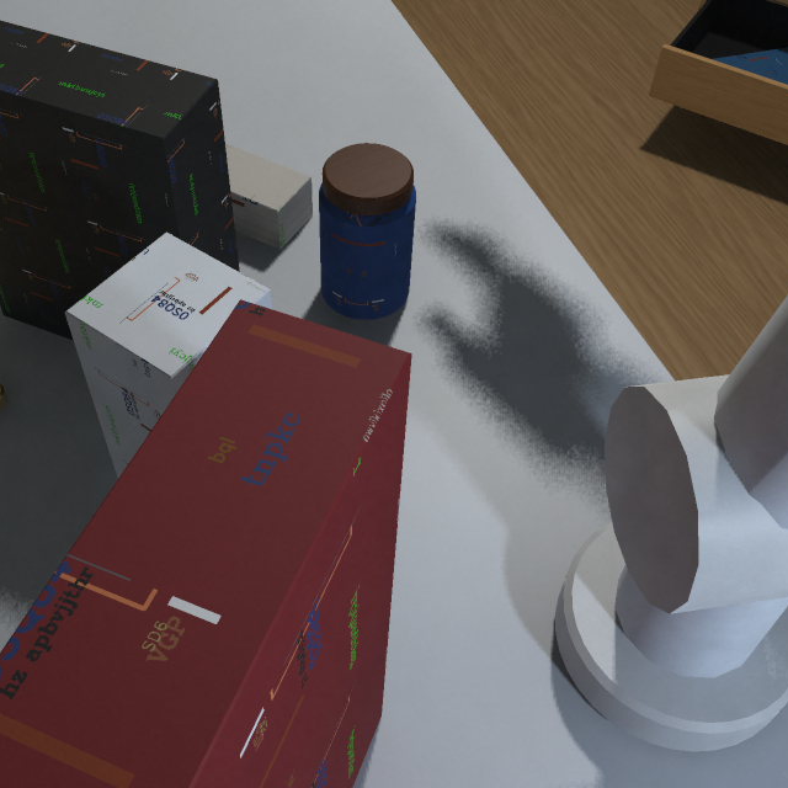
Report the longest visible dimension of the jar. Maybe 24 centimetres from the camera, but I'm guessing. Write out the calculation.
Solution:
Depth: about 67.8 cm
Edges: (367, 143), (367, 319)
Span in the image = 319 - 143 = 176 px
Focal length: about 980 px
True span = depth * span in the image / focal length = 67.8 * 176 / 980 = 12.2 cm
